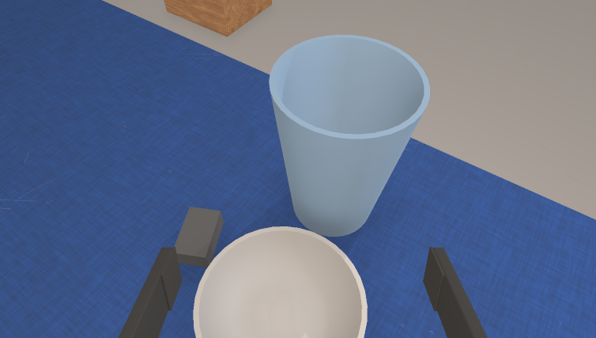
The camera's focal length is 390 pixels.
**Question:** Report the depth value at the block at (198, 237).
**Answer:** I'd estimate 25.3 centimeters.

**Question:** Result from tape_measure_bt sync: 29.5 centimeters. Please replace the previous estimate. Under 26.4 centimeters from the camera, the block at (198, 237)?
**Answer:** no

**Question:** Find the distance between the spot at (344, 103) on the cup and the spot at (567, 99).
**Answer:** Straight line: 205.5 centimeters.

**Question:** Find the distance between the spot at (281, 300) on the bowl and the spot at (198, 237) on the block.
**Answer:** 7.8 centimeters

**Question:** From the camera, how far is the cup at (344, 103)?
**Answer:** It's 29.8 centimeters away.

